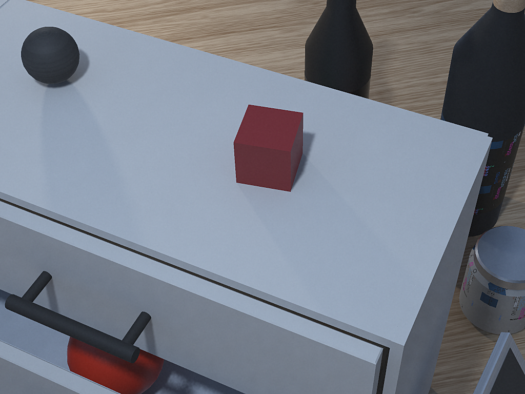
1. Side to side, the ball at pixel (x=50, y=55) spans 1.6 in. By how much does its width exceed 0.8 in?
0.8 in
